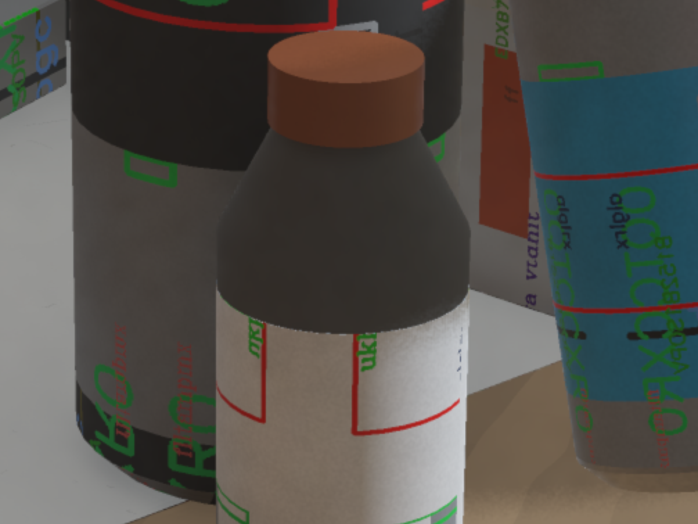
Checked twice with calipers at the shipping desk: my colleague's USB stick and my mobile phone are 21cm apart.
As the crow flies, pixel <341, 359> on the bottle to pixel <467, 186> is 19cm.
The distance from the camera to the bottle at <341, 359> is 70cm.
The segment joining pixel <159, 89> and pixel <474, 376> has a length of 14cm.
